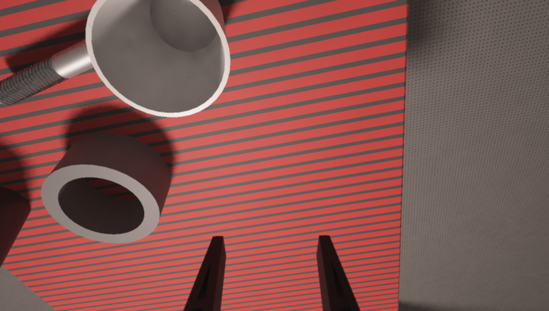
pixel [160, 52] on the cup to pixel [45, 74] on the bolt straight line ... 87 mm.
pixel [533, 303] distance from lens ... 1825 mm.
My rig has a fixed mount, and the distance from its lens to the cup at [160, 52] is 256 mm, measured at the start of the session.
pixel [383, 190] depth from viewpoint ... 374 mm.
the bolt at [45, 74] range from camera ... 255 mm.
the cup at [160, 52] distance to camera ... 256 mm.
